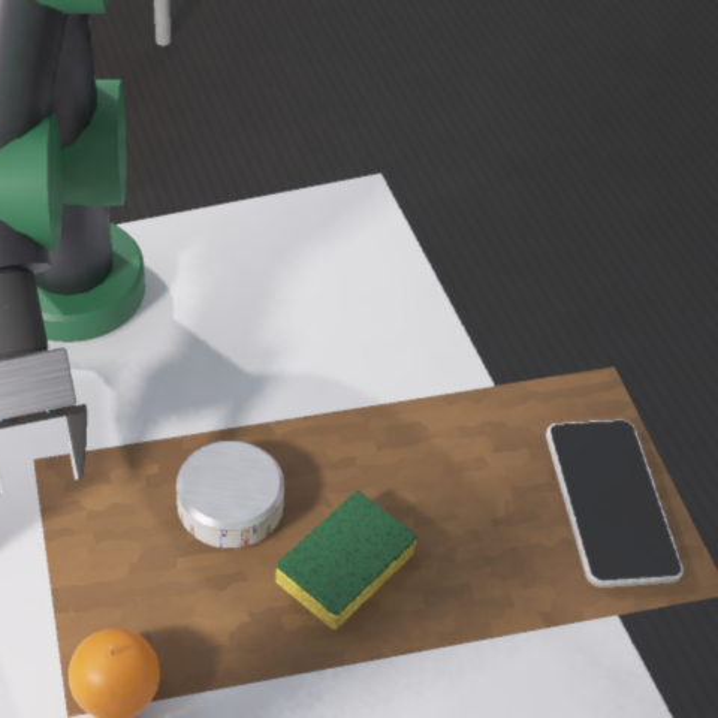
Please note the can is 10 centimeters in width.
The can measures 10 centimeters across.
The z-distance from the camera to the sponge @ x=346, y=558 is 122.2 centimeters.
